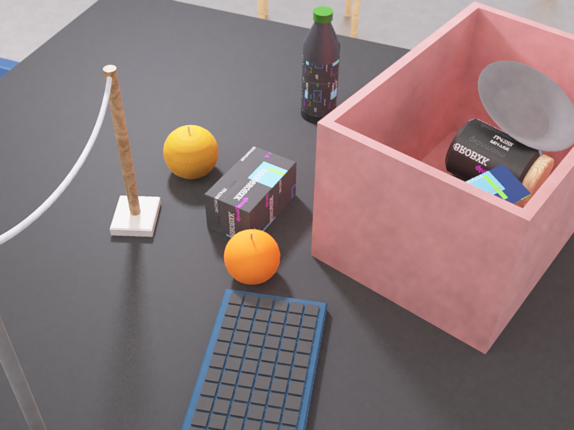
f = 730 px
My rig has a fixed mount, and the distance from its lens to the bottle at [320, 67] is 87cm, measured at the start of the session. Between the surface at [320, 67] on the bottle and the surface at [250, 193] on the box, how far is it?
20.5cm.
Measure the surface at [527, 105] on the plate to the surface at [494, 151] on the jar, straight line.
8.3cm.
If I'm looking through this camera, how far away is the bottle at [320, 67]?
87cm.
